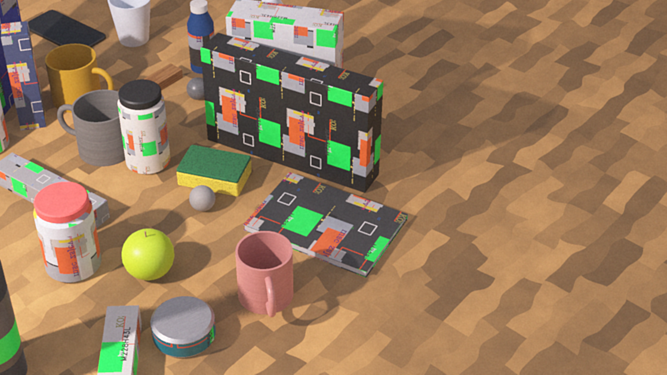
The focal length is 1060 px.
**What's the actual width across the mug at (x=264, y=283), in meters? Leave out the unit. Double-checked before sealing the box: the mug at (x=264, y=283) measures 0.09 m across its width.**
0.09

